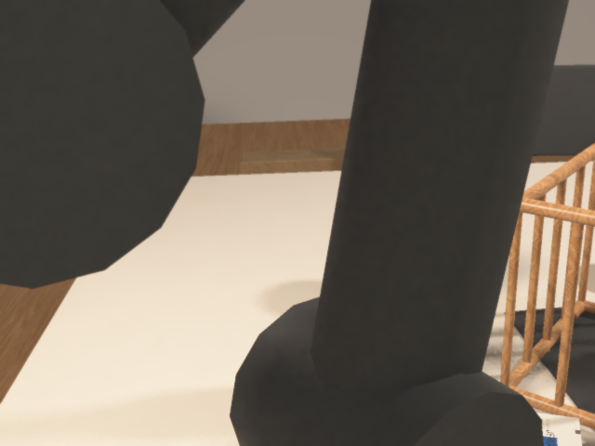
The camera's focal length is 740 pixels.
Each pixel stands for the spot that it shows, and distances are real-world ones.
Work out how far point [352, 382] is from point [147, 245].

around 0.735 meters

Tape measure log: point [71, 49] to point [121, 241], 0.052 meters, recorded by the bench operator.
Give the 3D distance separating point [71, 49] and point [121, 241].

0.052 meters

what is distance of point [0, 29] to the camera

around 0.169 meters

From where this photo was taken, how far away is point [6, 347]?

around 2.255 meters

